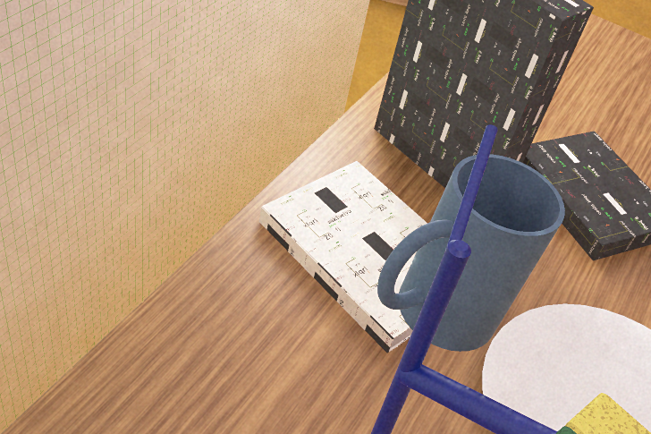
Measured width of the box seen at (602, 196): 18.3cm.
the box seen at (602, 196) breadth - 18.3cm
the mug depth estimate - 43.4cm
